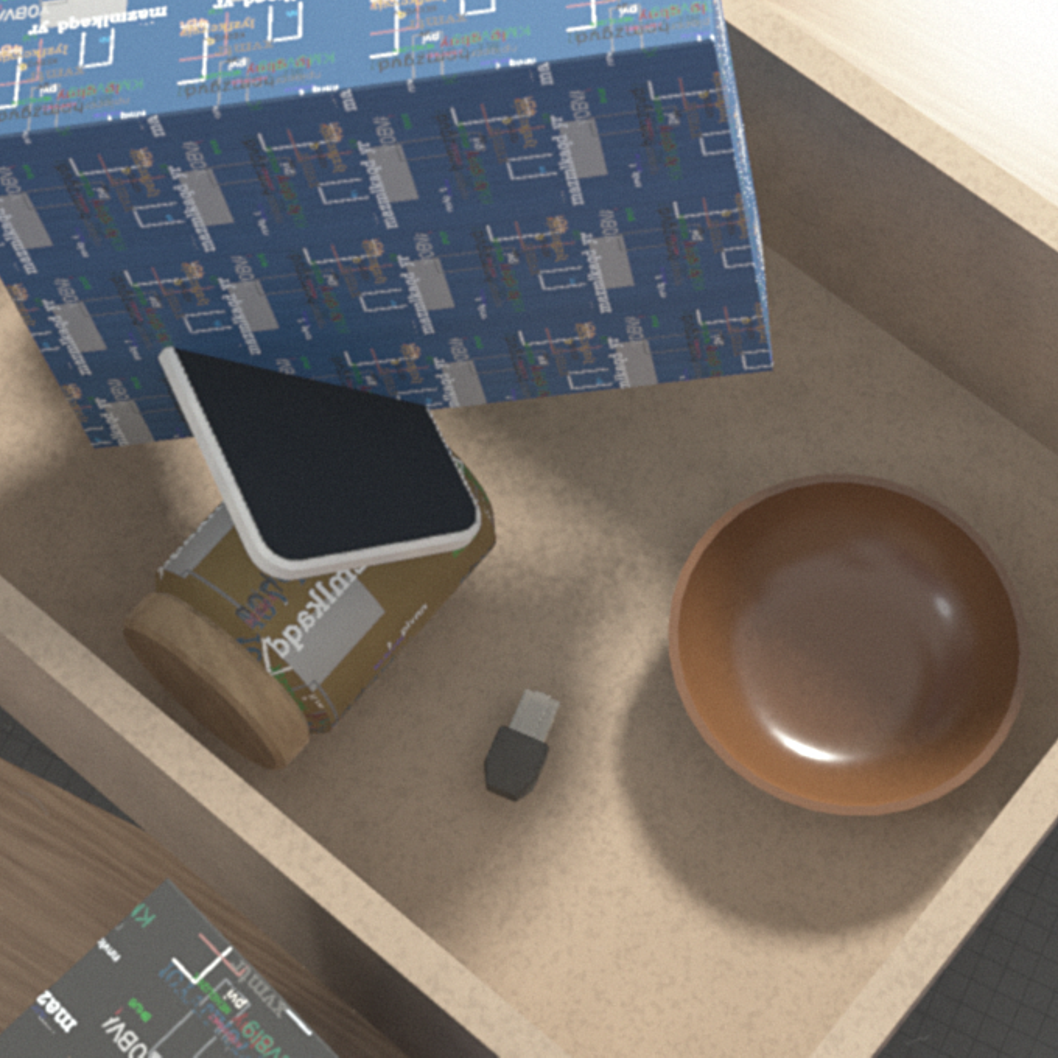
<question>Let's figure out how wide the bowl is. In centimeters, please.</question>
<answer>11.2 centimetres</answer>
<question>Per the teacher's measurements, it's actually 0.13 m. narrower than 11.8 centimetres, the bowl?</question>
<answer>nope</answer>
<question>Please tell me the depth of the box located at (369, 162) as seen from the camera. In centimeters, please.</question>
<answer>89 centimetres</answer>
